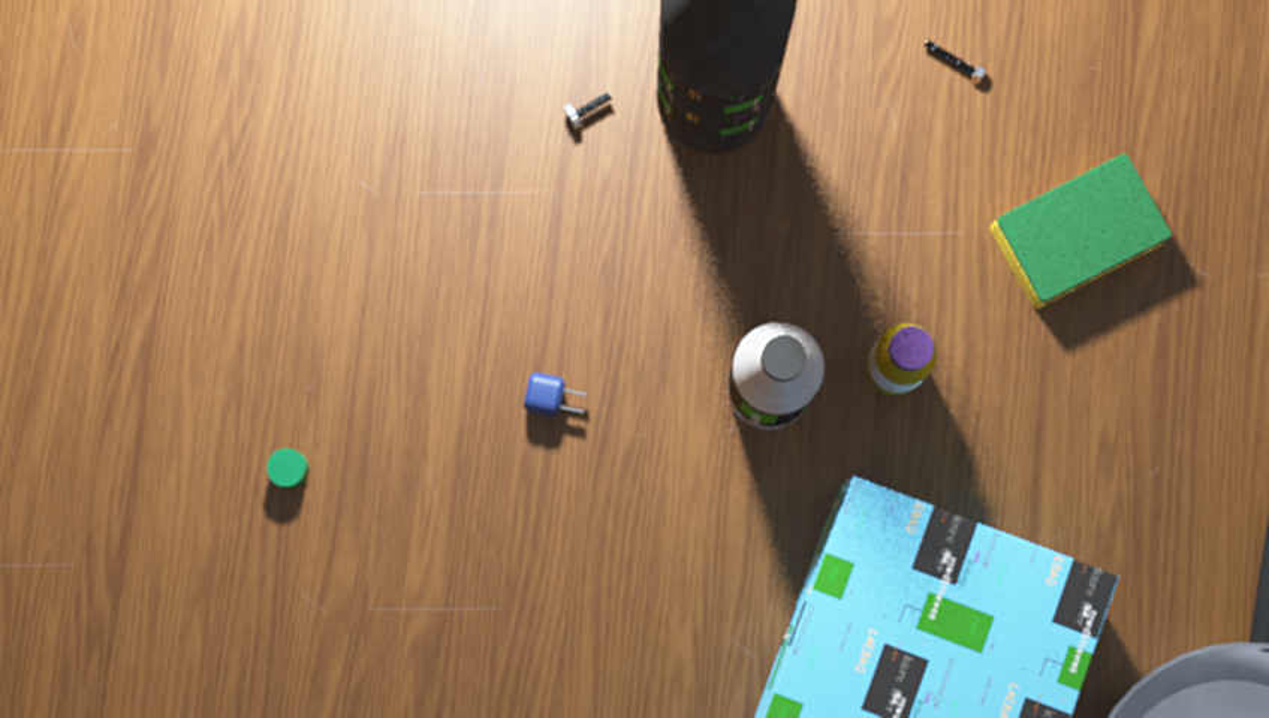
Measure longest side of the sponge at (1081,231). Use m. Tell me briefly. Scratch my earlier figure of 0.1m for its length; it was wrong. I'd put the sponge at (1081,231) at 0.11m.
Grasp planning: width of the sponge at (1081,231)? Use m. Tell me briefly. About 0.07m.
